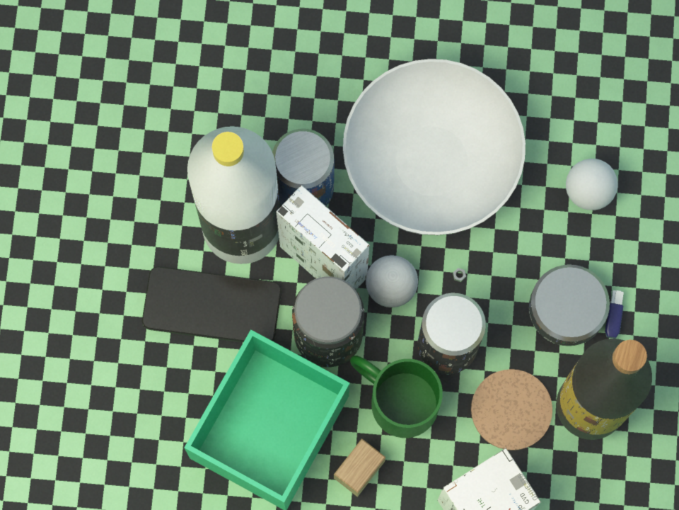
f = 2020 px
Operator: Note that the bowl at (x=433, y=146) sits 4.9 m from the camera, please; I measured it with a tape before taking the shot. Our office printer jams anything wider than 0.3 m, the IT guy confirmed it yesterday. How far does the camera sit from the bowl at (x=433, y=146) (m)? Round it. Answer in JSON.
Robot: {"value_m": 4.9}
